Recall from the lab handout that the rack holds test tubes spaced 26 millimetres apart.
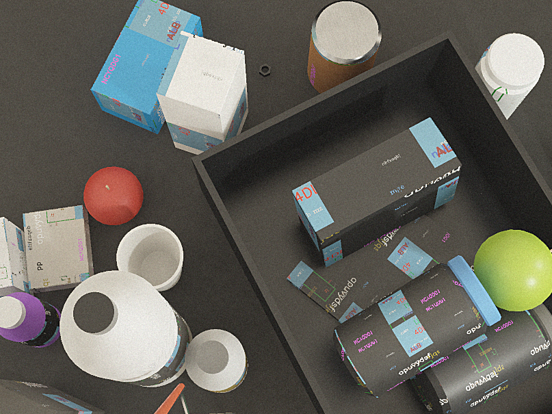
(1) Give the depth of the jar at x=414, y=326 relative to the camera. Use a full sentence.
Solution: The range from the camera to the jar at x=414, y=326 is 749 millimetres.
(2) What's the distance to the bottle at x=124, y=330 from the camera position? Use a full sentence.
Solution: The range from the camera to the bottle at x=124, y=330 is 630 millimetres.
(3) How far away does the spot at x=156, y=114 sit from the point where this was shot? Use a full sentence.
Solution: In camera coordinates, the spot at x=156, y=114 has a depth of 920 millimetres.
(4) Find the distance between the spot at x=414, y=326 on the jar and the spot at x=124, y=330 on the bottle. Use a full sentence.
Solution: The Euclidean distance from the spot at x=414, y=326 on the jar to the spot at x=124, y=330 on the bottle measures 269 millimetres.
